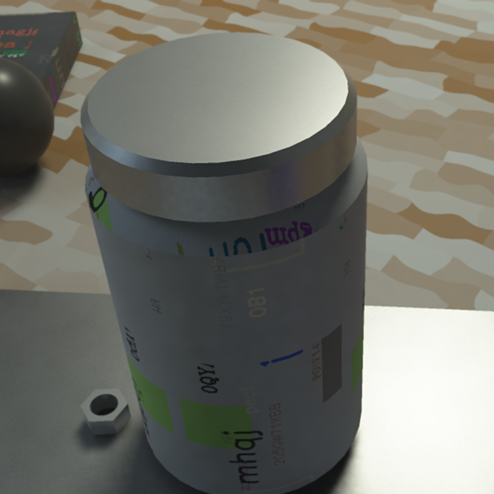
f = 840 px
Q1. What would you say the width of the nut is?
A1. The nut: about 1.3 cm.

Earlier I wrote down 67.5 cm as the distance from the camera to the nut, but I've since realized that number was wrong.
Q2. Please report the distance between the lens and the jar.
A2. Approximately 17.3 cm.

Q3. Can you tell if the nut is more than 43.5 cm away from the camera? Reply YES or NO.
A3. NO.

